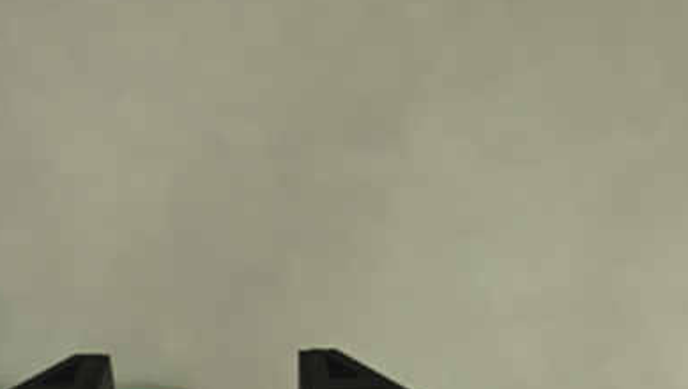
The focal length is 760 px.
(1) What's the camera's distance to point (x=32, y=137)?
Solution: 30.5 cm.
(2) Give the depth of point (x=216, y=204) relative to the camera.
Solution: 32.3 cm.
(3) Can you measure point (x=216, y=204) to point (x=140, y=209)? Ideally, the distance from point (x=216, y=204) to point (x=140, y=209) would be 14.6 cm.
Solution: 3.3 cm.
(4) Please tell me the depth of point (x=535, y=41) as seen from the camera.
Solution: 31 cm.
